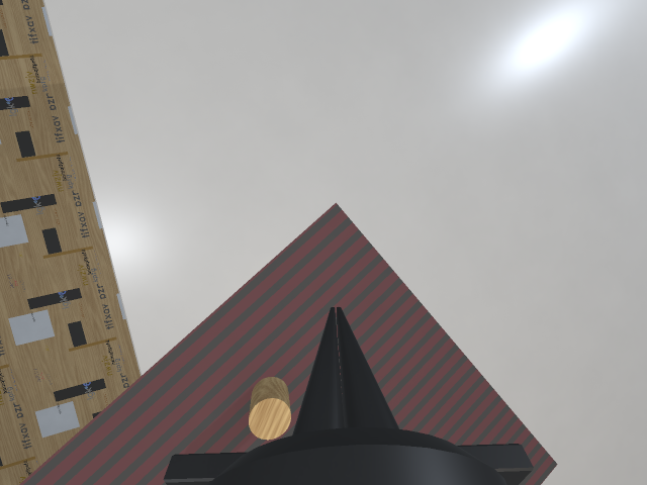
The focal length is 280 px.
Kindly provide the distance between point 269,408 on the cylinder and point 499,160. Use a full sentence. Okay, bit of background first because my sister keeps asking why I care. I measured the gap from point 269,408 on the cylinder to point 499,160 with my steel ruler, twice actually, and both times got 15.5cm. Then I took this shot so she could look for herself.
Between point 269,408 on the cylinder and point 499,160, the distance is 15.5cm.
